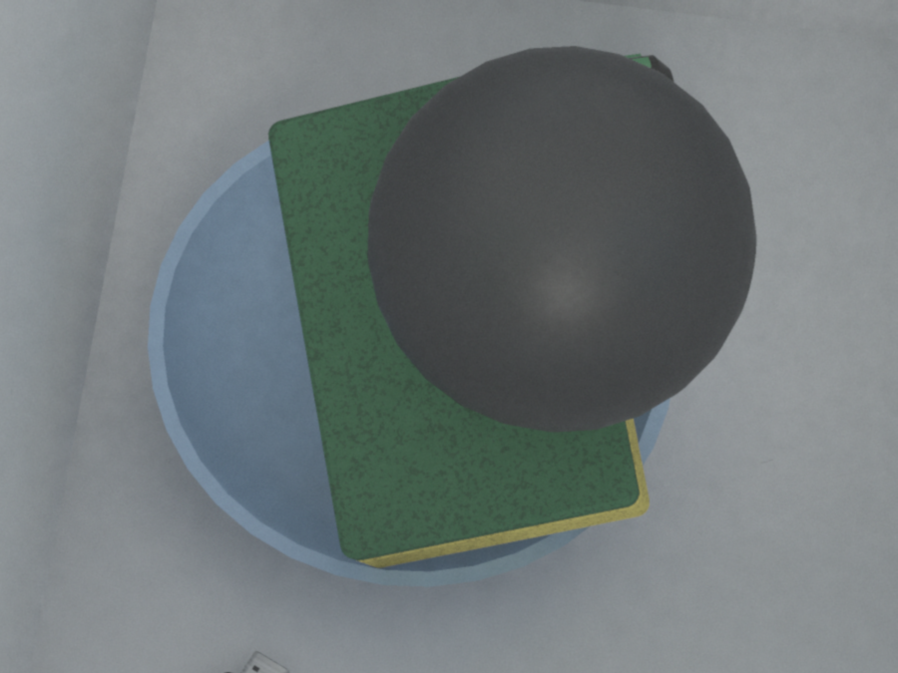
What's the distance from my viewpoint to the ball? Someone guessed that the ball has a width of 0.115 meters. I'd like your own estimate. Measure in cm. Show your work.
Real span ~ 6.4 cm
Edge pixels: (384, 160), (738, 317)
Apparent span = sqrt((738 - 384)**2 + (317 - 160)**2) = 387 px
Focal length ~ 2410 px
Depth = focal length * real span / apparent span = 2410 * 6.4 / 387 = 39.9 cm
